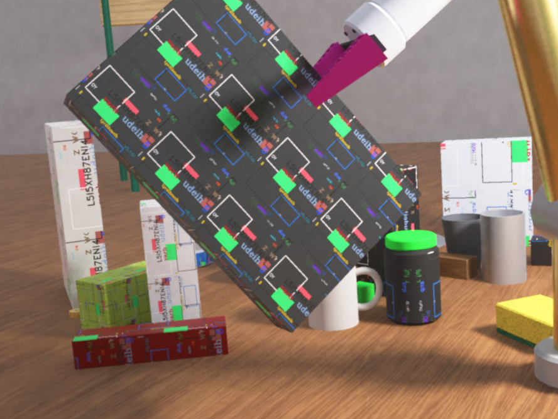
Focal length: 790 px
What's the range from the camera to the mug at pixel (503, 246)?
Around 1244 mm.

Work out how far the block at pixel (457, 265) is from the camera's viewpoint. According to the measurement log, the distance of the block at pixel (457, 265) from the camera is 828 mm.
828 mm.

